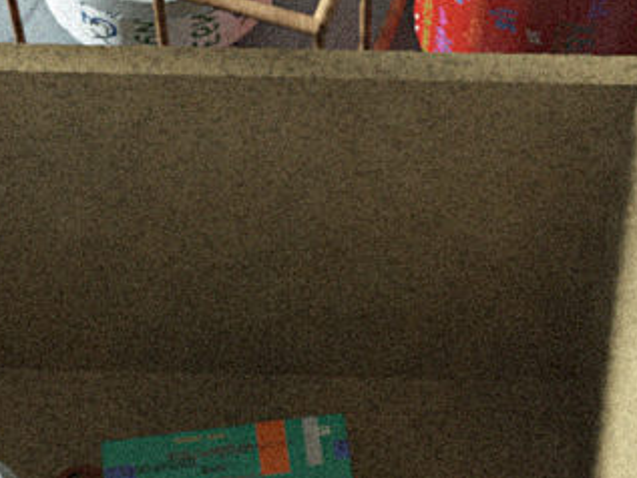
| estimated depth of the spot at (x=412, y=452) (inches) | 25.4 |
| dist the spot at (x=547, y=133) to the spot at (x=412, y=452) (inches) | 5.9 |
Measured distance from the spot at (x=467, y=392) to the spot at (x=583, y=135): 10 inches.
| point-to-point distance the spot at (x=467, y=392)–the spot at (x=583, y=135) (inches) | 10 |
